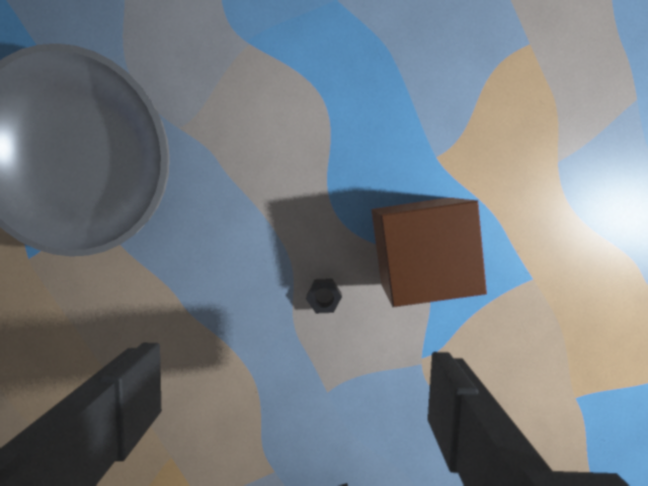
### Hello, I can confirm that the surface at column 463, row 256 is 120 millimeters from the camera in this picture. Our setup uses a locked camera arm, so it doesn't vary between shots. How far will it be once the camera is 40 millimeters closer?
80 millimeters.

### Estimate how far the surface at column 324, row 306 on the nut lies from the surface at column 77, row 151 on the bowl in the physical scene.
107 millimeters.

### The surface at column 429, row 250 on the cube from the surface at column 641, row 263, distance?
92 millimeters.

